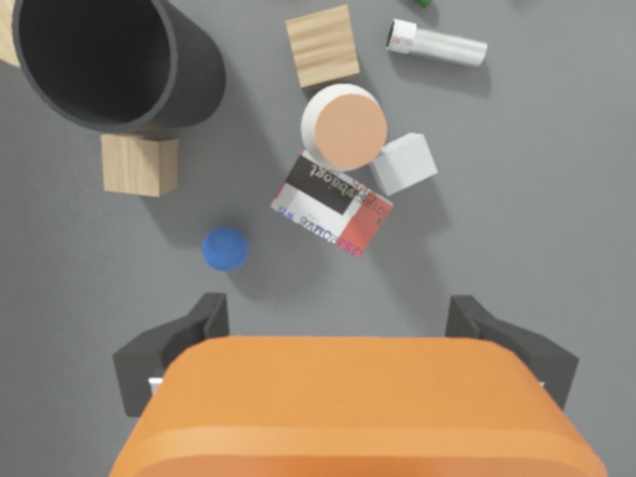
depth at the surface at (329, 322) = 32.8 cm.
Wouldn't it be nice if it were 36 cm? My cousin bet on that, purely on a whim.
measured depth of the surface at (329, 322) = 32.8 cm.
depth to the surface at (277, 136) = 27.7 cm.
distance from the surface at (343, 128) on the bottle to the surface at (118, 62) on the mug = 19.1 cm.
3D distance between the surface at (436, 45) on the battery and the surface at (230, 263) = 21.1 cm.
